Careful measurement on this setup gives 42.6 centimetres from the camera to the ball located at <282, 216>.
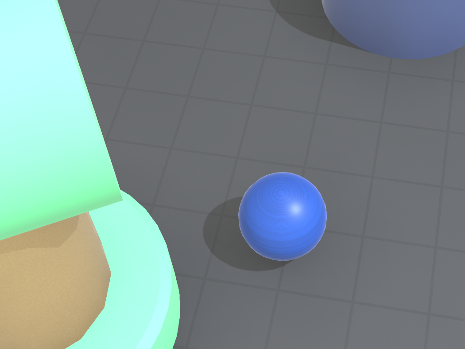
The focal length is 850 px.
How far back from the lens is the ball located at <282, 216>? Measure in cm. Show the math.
Depth = 42.6 cm (your figure)
So the depth is 42.6 cm.
